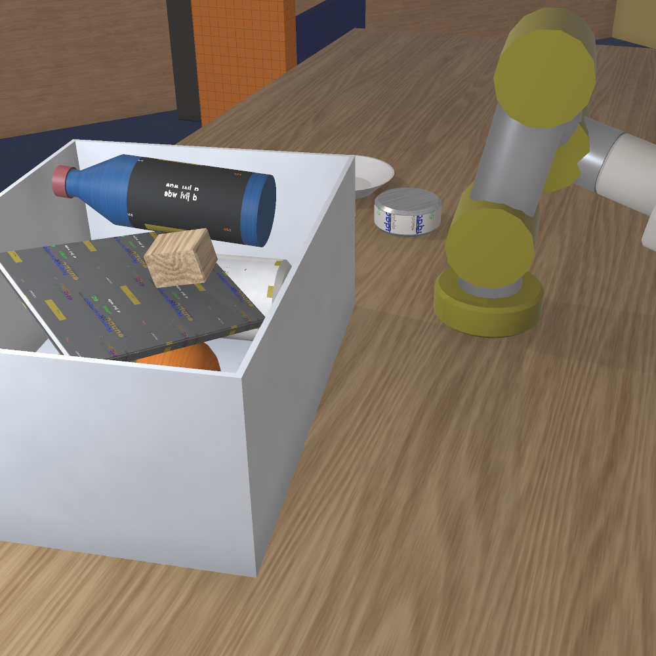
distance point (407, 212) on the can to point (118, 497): 60 centimeters.
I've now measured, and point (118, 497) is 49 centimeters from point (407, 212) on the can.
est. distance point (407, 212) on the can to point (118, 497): 49 centimeters.
